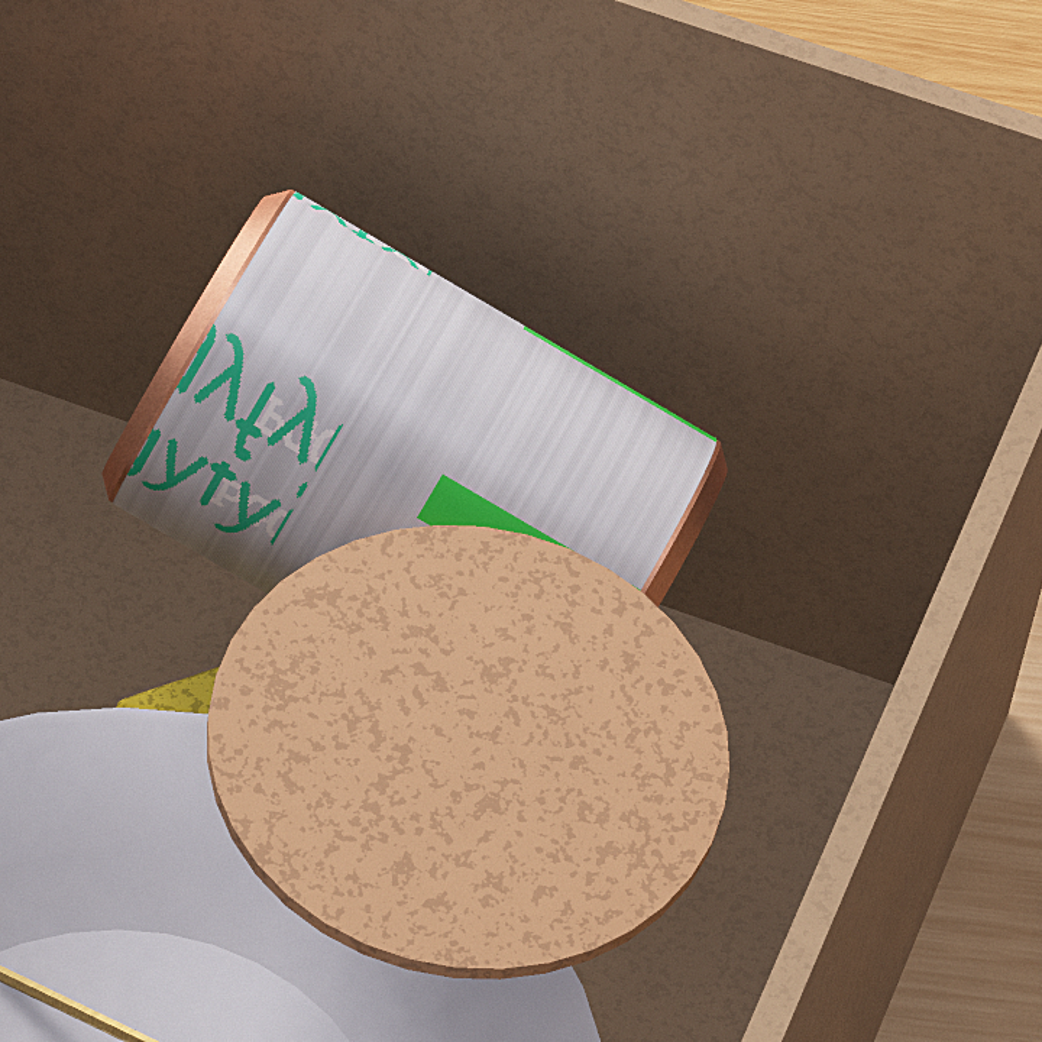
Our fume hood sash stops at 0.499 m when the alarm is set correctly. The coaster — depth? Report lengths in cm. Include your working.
Physical span ≈ 10.1 cm
Edge pixels: (210, 706), (724, 798)
Span in pixels = √((724 − 210)² + (798 − 706)²) = 522 px
Focal length ≈ 5520 px
Distance = focal length × physical span ÷ span in pixels = 5520 × 10.1 ÷ 522 = 106.8 cm
